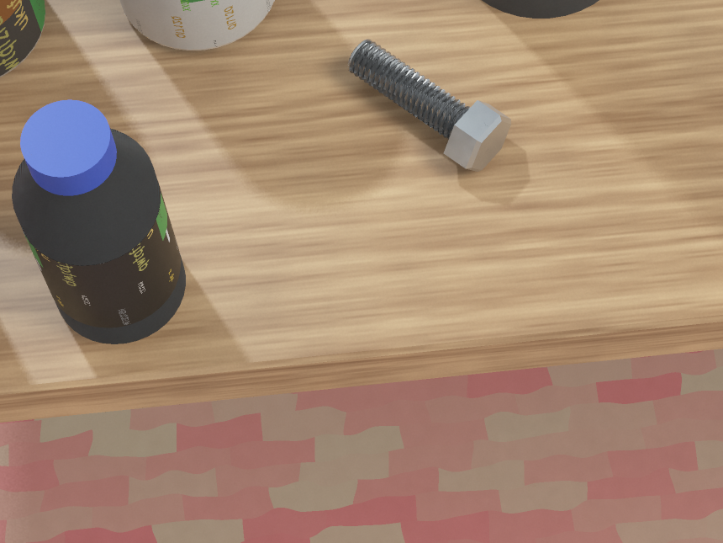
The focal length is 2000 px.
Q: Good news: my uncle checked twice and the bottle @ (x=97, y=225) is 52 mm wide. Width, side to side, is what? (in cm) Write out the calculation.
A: Physical size: about 5.2 cm (given)
No estimate is needed, so the answer is 5.2 cm.
